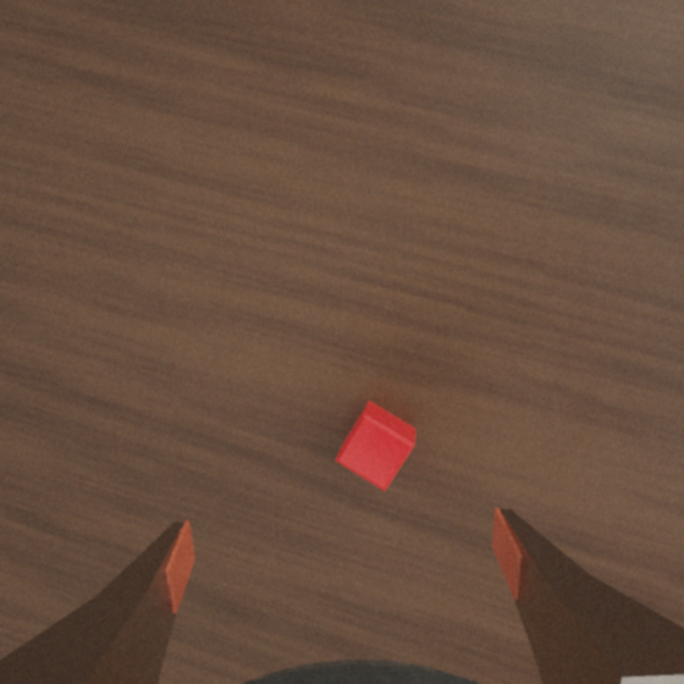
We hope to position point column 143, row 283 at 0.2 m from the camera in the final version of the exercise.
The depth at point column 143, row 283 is 0.24 m.
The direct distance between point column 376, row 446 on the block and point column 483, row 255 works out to 0.09 m.
